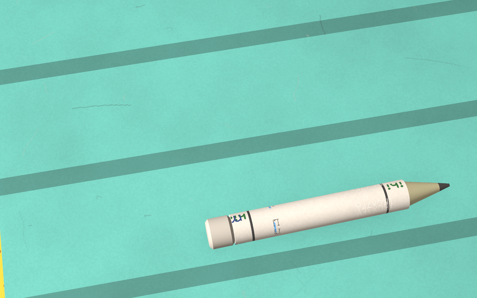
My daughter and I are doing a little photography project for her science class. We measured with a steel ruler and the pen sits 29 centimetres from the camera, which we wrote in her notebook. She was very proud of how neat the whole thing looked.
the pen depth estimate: 29 centimetres
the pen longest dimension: 9 centimetres
